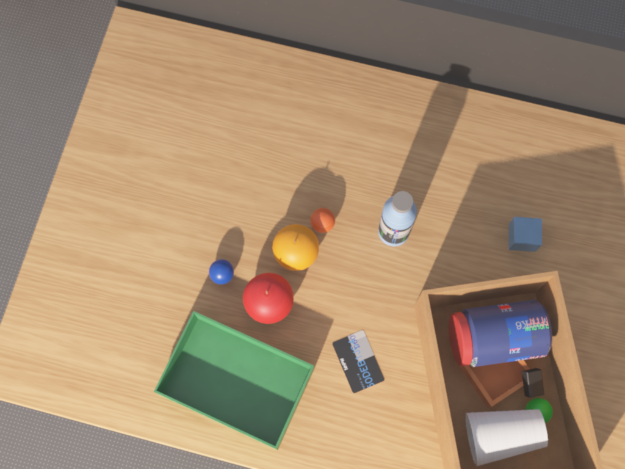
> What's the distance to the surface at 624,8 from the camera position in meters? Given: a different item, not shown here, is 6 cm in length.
The depth of the surface at 624,8 is 2.53 m.
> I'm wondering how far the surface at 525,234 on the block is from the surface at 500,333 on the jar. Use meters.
A string stretched from the surface at 500,333 on the jar to the surface at 525,234 on the block would measure 0.2 m.
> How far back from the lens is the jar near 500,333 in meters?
The range from the camera to the jar near 500,333 is 1.26 m.
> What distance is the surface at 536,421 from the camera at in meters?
The surface at 536,421 is at a depth of 1.26 m.
